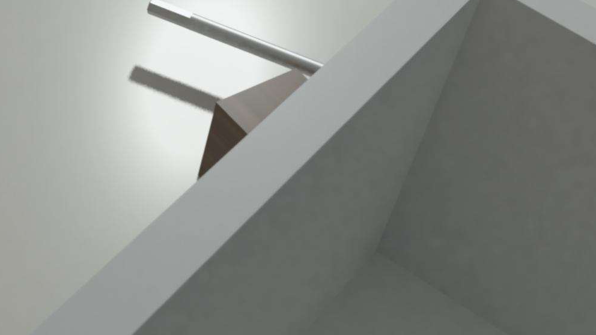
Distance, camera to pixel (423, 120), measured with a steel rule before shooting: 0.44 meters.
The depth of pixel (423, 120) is 0.44 meters.
